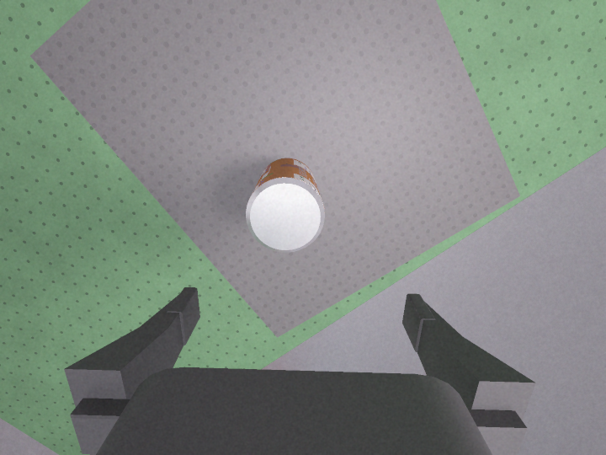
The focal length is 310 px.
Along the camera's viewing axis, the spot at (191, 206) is 37.5 cm out.
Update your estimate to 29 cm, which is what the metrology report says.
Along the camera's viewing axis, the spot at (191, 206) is 29 cm out.
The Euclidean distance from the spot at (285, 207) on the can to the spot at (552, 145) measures 26.1 cm.
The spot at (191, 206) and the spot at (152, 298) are 11.4 cm apart.
